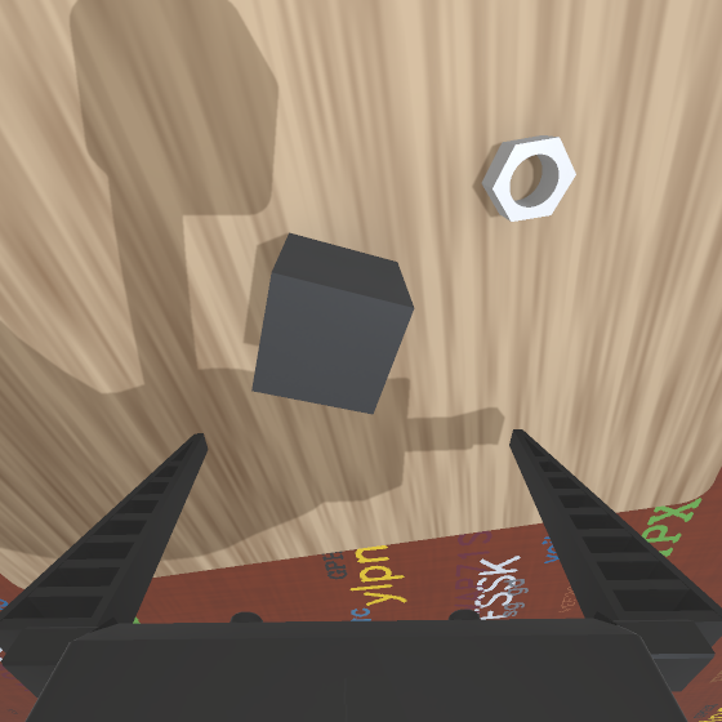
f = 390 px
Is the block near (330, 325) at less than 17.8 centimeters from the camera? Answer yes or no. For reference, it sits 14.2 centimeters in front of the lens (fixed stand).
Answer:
yes
